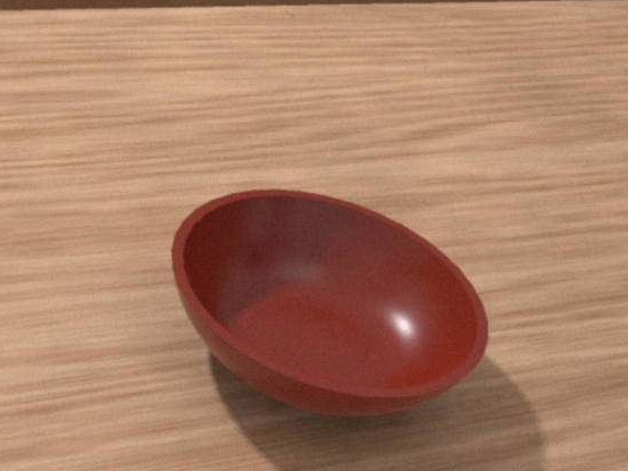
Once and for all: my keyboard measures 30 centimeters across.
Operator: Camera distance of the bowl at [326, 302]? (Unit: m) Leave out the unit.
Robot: 0.487
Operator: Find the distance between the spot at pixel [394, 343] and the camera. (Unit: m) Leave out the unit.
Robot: 0.479
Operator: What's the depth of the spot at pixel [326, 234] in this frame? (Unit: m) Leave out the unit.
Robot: 0.493
